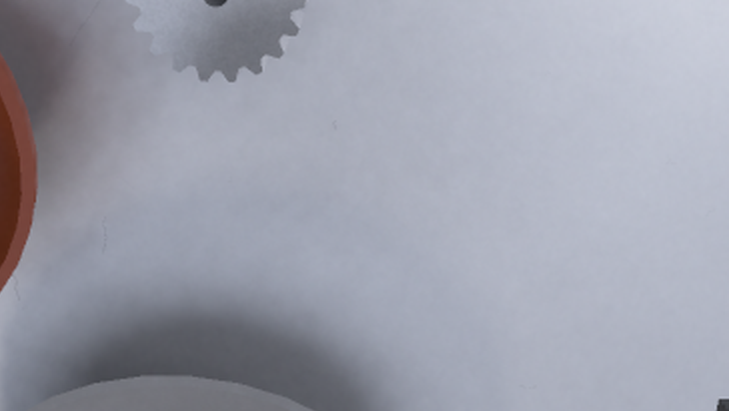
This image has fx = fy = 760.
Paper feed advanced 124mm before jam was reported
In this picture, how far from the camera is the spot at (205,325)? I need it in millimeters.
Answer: ~213mm
